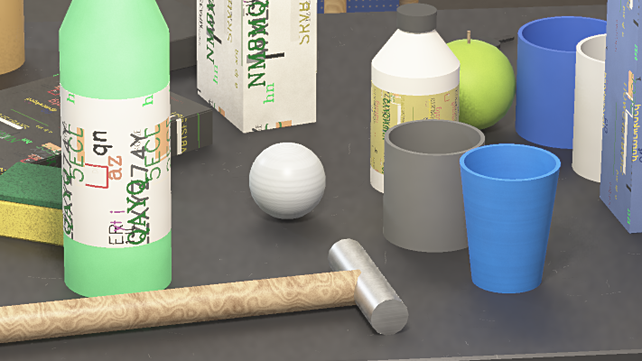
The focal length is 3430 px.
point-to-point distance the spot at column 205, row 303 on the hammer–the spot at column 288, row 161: 0.19 m.
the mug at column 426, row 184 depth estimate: 2.47 m.
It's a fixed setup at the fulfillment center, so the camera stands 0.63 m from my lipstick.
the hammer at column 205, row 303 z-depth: 2.36 m.
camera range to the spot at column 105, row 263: 2.4 m.
